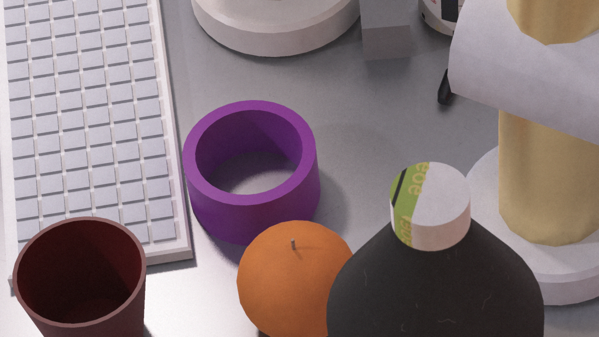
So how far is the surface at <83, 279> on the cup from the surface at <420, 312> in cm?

61.5 centimeters

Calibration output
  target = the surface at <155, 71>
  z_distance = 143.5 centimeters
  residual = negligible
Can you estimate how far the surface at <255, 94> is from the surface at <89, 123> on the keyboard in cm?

12.7 centimeters

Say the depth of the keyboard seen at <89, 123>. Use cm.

140.5 centimeters

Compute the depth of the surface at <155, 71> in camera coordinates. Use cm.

143.5 centimeters

